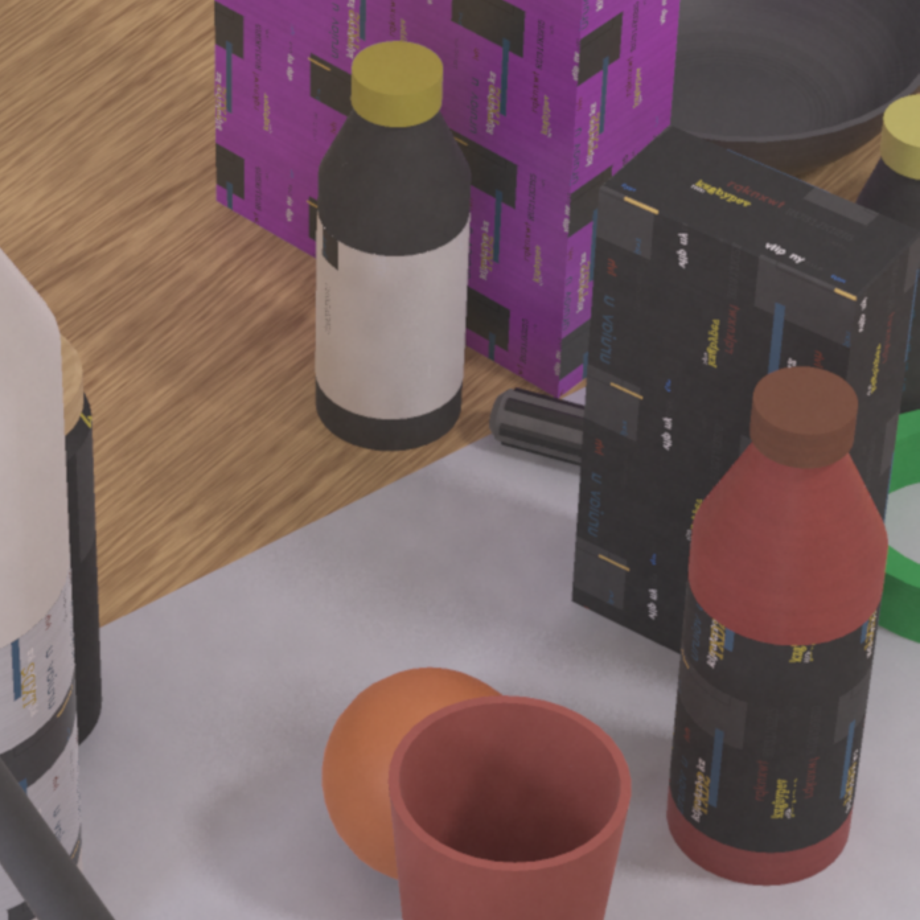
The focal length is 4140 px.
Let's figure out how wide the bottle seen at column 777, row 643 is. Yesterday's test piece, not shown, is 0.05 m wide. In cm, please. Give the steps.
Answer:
Depth ≈ 123.4 cm
Endpoints: (685, 614), (875, 638)
Apparent size = √((875 - 685)² + (638 - 614)²) = 192 px
Actual size = depth × apparent size / focal length = 123.4 × 192 / 4140 = 5.7 cm
